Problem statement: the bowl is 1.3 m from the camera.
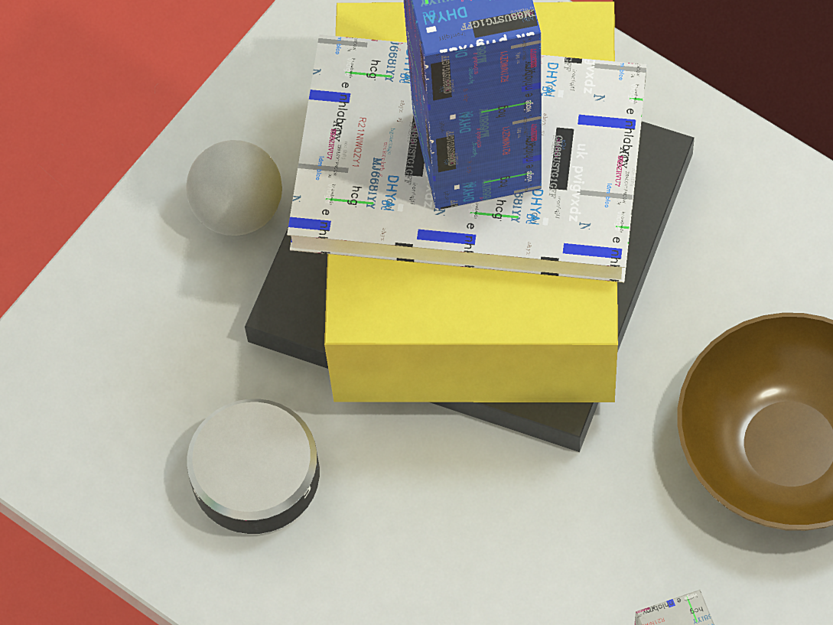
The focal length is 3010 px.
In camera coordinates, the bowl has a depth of 1.3 m.
